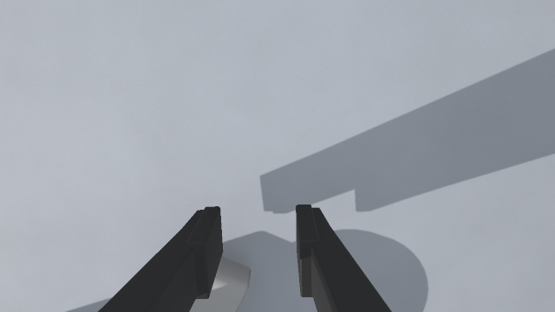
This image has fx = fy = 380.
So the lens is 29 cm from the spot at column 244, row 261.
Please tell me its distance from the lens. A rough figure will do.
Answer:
29 cm
